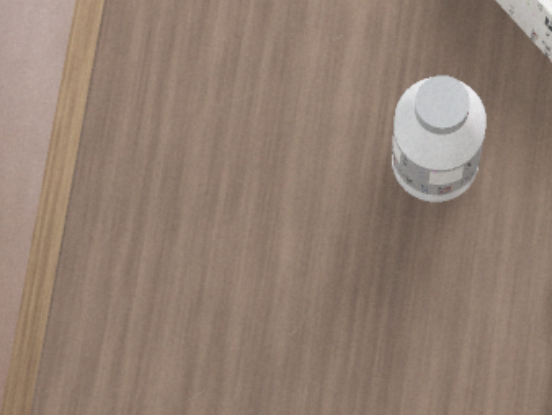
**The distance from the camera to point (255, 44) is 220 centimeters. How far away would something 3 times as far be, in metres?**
6.6

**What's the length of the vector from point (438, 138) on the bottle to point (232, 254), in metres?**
0.21

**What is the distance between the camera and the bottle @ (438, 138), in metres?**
2.04

